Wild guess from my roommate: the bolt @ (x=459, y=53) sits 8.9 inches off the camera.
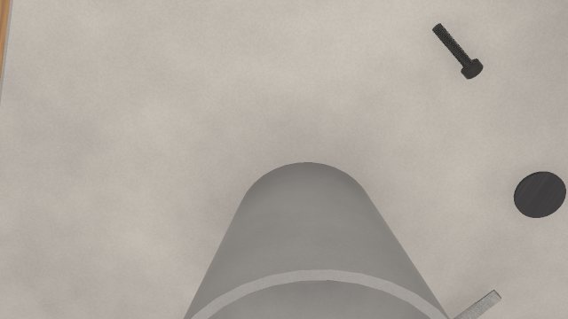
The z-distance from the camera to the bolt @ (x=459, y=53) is 8.1 inches.
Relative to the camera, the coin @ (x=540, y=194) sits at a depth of 9.1 inches.
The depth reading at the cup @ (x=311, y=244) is 5.8 inches.
